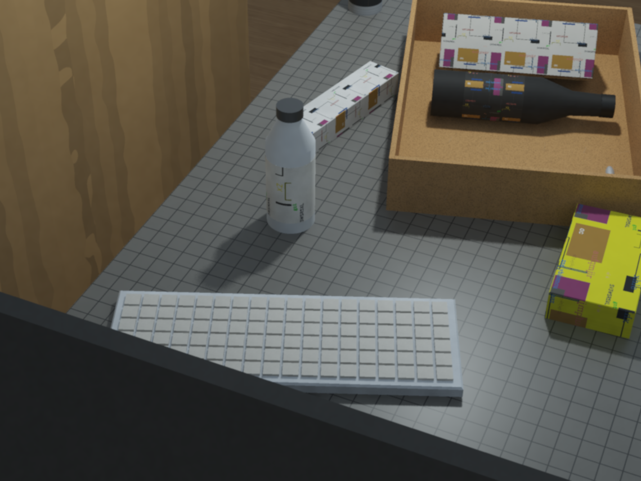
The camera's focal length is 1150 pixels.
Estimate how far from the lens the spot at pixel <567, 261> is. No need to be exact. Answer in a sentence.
The depth is 124 cm.
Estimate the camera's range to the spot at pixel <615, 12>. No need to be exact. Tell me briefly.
About 159 cm from the camera.
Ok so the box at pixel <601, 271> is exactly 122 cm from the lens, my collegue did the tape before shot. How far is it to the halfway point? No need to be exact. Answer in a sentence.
Going by the figure you gave, it's 61 cm.
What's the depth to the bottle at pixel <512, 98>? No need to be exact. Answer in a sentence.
The camera is 145 cm from the bottle at pixel <512, 98>.
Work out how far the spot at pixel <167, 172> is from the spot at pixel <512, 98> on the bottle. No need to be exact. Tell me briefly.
Straight line: 64 cm.
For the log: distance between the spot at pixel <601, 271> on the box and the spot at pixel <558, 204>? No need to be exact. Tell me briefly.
Straight line: 13 cm.
